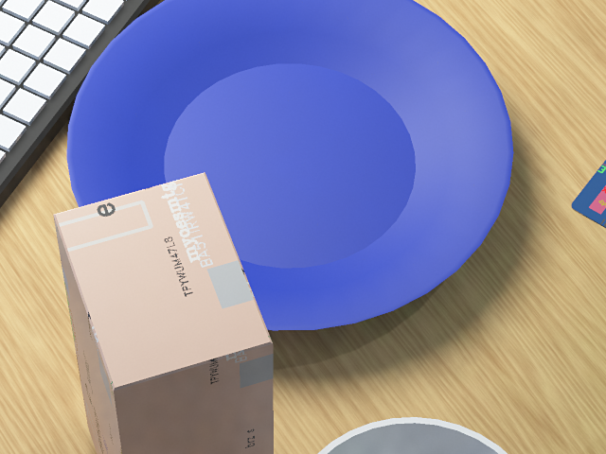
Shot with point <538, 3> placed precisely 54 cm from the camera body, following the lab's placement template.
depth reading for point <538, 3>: 54 cm.
